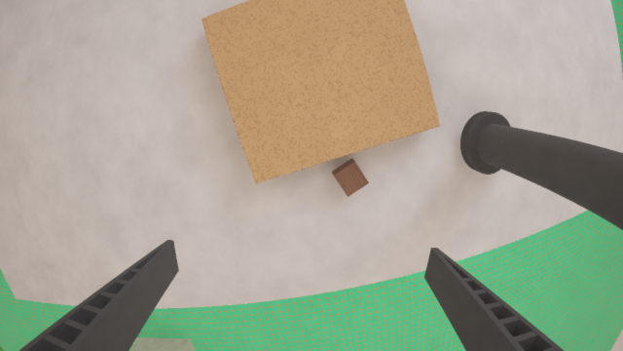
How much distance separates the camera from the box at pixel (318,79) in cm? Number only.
31
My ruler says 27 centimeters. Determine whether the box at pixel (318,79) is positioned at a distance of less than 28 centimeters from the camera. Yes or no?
yes
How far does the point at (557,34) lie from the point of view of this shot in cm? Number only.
29
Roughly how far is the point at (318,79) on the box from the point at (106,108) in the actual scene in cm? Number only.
27
